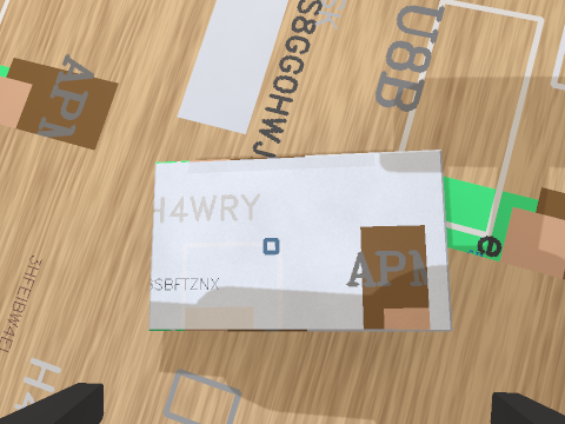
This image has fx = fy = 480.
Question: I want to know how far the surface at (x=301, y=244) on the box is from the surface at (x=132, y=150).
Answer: 108 mm

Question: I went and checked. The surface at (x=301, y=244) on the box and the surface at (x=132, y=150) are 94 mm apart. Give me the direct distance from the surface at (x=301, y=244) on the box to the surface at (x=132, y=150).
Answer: 94 mm

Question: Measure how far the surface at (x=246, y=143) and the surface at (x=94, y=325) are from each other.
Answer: 95 mm

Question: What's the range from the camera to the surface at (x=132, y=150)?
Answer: 202 mm

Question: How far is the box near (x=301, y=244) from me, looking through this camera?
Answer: 150 mm

